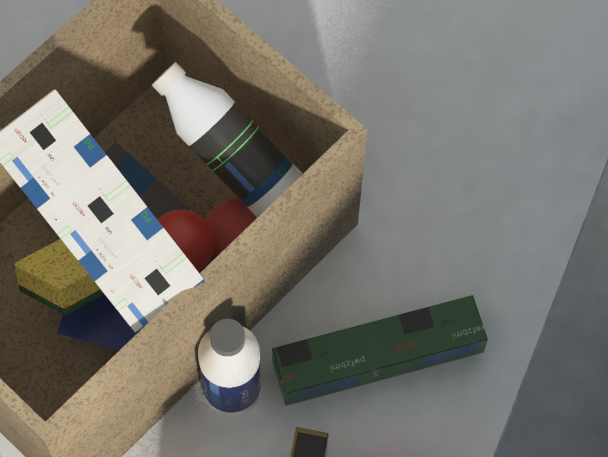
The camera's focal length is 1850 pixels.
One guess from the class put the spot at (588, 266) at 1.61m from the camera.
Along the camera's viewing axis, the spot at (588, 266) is 2.74m out.
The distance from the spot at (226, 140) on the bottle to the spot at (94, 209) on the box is 0.16m.
